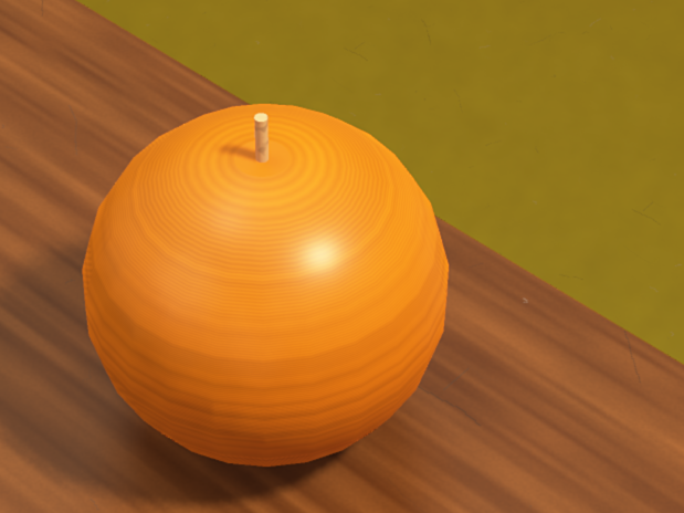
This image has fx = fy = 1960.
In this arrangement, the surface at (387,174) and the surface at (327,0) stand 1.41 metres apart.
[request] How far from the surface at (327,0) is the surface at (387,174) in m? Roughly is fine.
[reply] 1.41 metres
